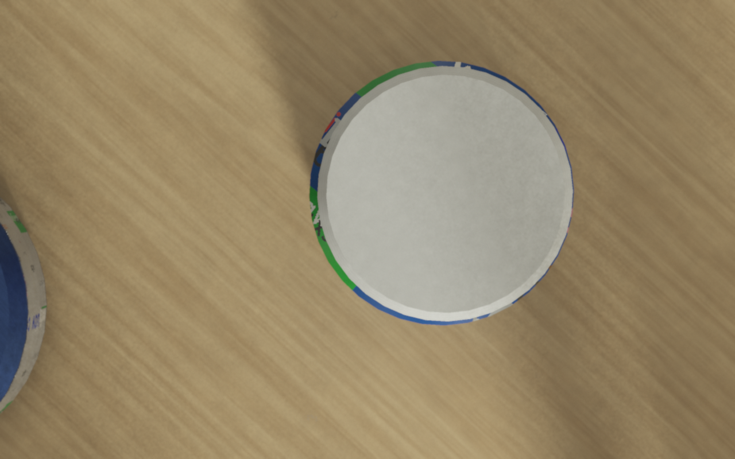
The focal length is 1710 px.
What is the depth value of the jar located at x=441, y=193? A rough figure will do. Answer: 15 in
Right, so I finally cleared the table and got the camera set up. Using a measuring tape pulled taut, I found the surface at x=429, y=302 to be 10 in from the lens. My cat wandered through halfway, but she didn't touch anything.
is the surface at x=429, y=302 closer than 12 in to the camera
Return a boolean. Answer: True
